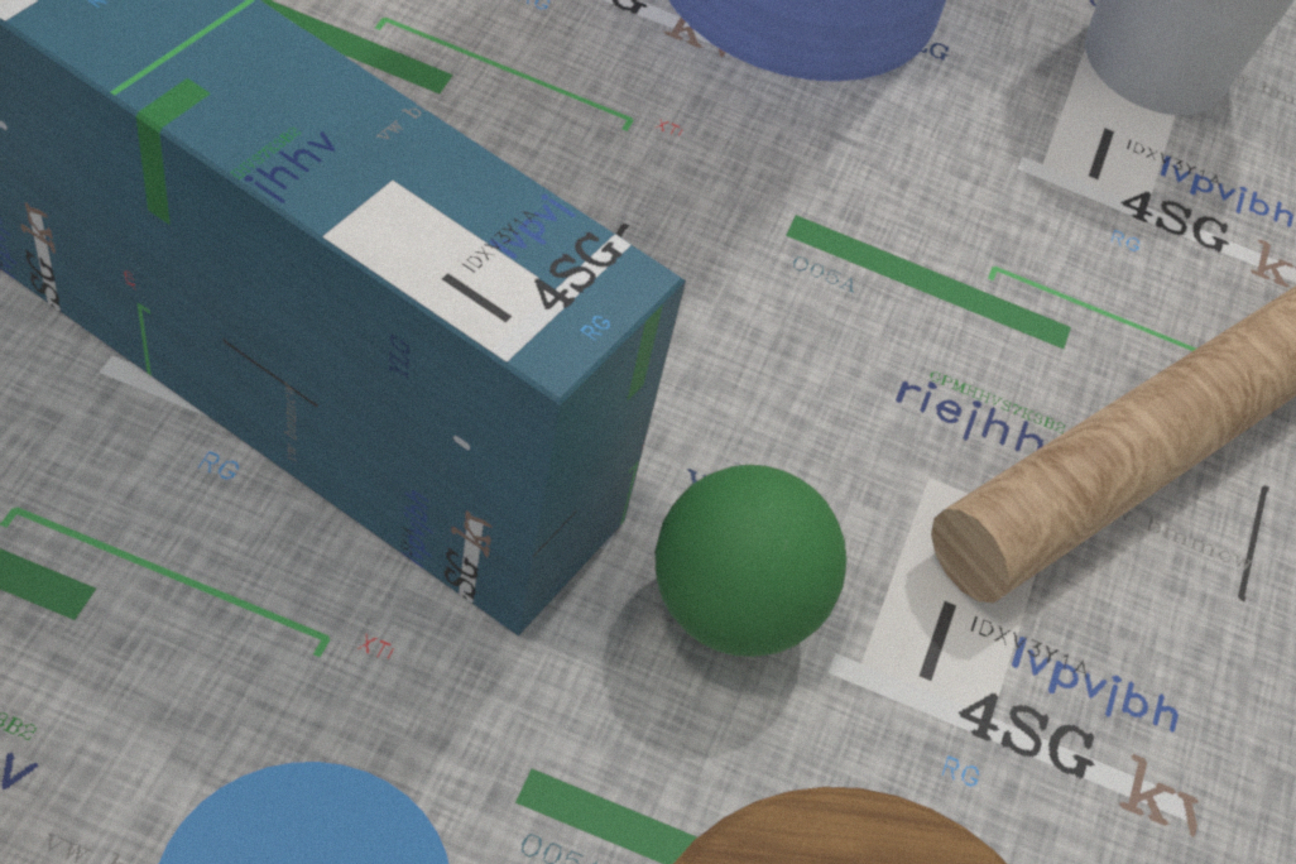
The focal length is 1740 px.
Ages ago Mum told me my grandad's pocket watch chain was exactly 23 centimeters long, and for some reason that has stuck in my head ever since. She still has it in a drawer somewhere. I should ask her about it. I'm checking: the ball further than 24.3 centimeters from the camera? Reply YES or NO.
YES
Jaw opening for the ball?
4.1 centimeters
